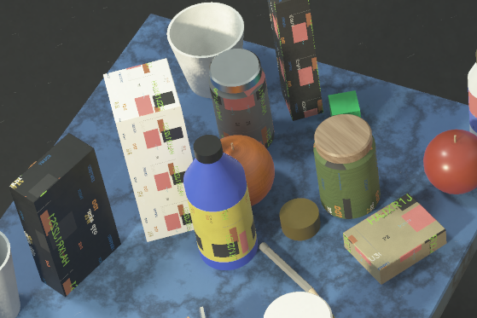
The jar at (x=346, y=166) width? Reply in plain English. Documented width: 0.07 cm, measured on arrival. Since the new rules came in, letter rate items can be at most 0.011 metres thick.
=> I think there's been a mix-up: it looks like 0.07 metres, not 0.07 cm.
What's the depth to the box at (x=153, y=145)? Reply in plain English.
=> 1.93 metres, roughly.
